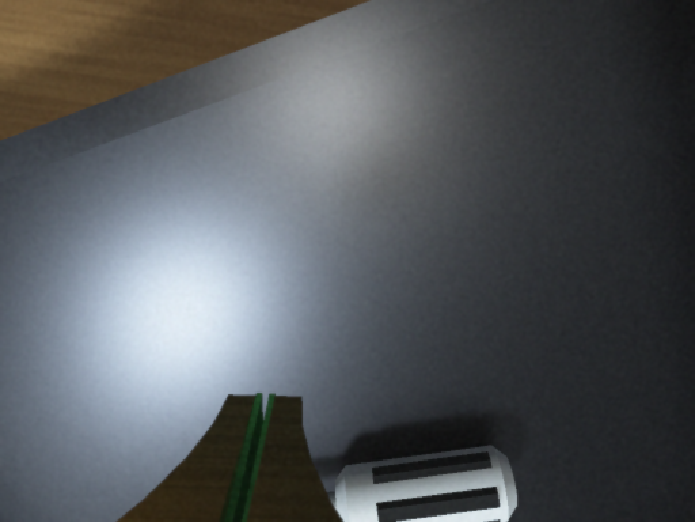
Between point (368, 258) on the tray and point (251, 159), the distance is 35 mm.
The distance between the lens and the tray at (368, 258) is 136 mm.
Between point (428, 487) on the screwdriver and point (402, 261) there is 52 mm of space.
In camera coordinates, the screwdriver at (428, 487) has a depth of 133 mm.
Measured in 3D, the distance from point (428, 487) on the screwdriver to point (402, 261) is 52 mm.
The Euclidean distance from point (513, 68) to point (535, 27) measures 8 mm.
